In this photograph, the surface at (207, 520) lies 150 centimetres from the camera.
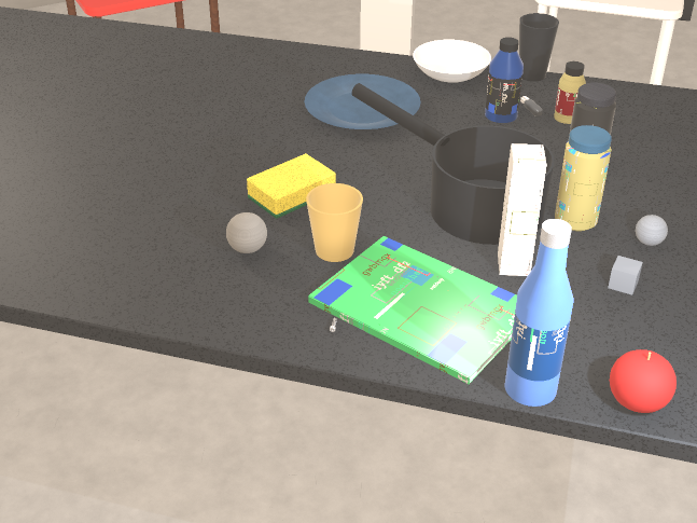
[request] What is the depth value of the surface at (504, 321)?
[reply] The camera is 92 centimetres from the surface at (504, 321).
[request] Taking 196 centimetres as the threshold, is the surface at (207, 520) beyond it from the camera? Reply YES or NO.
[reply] NO.
